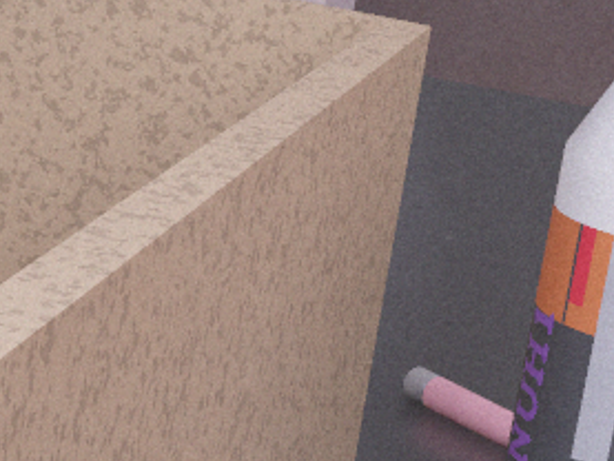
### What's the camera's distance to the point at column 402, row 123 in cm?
Maybe 65.4 cm.

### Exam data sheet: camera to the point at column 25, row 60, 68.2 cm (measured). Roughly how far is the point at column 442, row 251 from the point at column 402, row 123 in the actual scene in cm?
31.2 cm

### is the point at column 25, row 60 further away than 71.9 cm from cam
no

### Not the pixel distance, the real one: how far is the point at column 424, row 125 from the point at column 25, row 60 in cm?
I get 53.4 cm.

